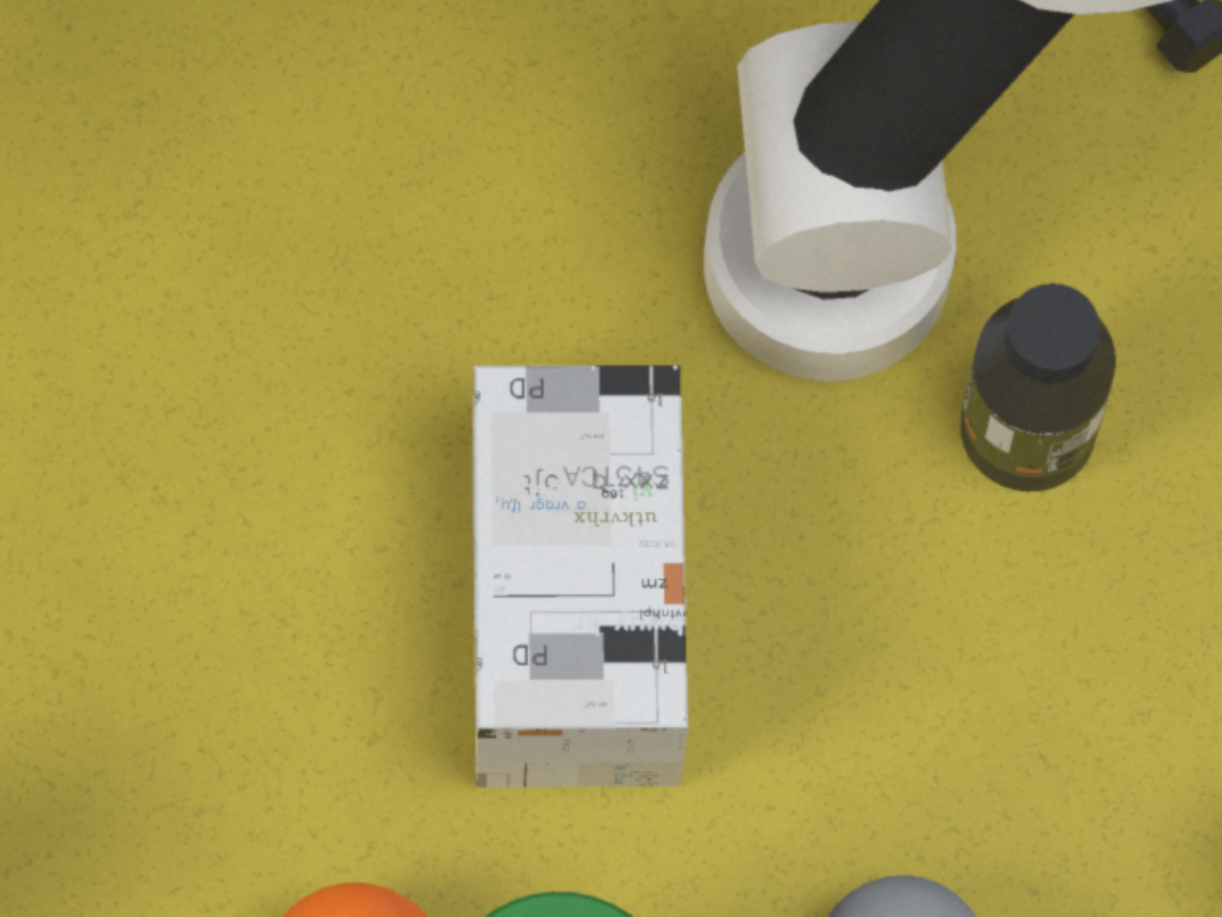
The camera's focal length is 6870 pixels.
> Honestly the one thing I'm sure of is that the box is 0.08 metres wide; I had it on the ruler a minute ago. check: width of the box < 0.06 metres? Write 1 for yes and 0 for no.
0
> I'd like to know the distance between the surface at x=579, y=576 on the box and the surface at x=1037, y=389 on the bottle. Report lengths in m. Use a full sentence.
The Euclidean distance from the surface at x=579, y=576 on the box to the surface at x=1037, y=389 on the bottle measures 0.19 metres.
